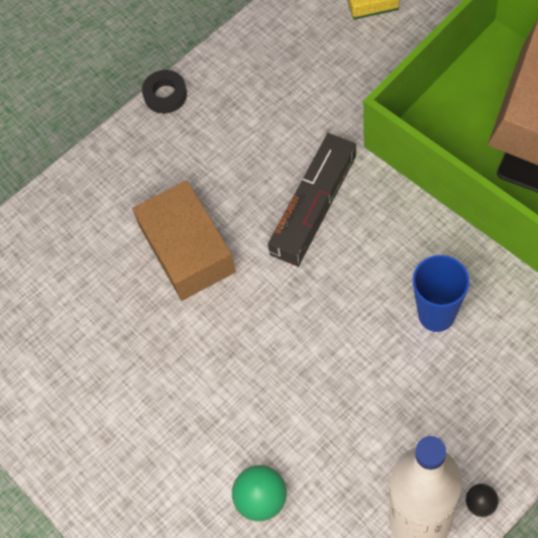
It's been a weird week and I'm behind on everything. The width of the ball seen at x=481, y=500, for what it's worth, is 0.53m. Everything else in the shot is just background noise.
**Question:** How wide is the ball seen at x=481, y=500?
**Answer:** That 0.53m doesn't fit this picture. I'd estimate 0.04m.

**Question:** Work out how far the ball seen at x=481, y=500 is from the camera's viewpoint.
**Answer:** about 1.39m

